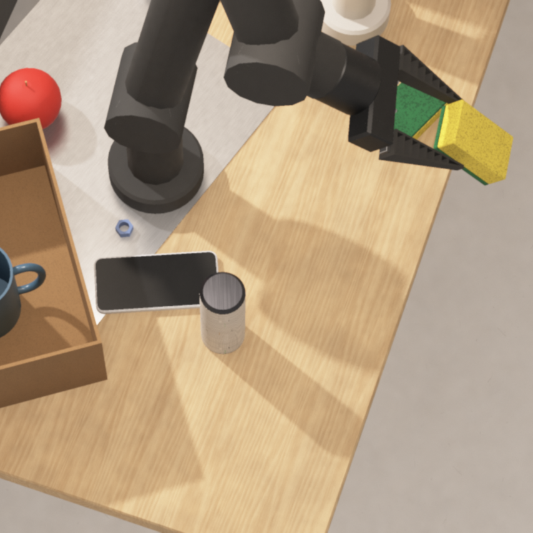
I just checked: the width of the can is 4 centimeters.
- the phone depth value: 195 centimeters
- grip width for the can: 4 centimeters
